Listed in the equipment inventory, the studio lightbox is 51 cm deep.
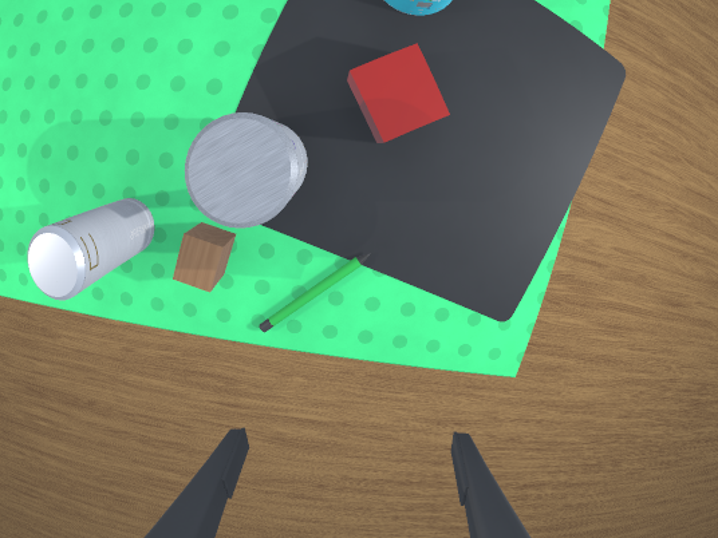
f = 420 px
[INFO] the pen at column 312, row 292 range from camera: 38.3 cm
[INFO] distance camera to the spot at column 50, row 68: 30.9 cm
